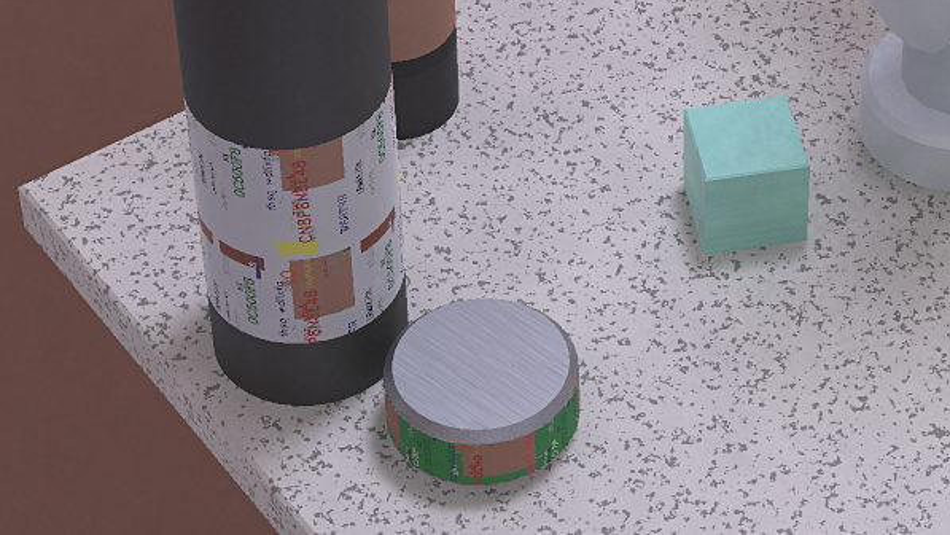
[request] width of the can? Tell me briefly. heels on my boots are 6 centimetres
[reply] Around 8 centimetres across.
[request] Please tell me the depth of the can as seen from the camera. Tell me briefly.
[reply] Roughly 145 centimetres.
